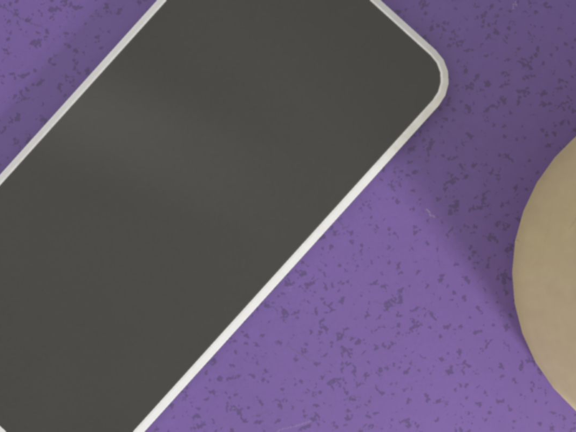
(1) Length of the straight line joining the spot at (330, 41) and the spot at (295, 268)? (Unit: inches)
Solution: 2
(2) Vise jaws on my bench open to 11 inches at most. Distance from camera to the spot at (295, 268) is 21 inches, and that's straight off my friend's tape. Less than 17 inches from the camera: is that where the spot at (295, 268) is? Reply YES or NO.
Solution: NO.
